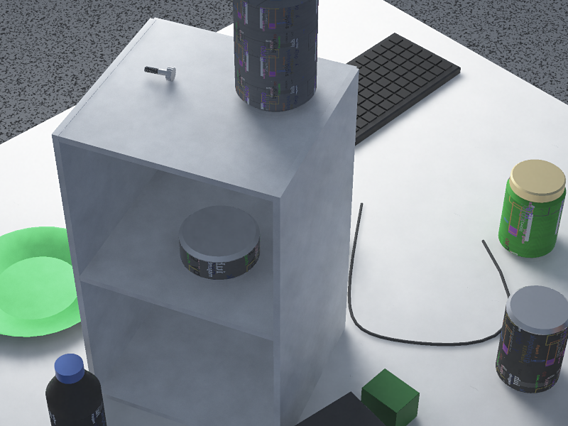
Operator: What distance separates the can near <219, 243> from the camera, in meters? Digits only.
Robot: 1.313
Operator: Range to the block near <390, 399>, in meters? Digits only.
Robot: 1.404
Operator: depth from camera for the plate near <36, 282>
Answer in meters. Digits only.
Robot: 1.585
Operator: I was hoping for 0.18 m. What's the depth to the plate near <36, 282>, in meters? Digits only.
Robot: 1.585
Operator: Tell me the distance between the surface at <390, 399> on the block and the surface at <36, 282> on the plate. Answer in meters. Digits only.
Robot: 0.478
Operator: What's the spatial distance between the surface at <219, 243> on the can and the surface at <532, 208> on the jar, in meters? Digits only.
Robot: 0.447
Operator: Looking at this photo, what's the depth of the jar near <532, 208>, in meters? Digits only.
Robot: 1.56
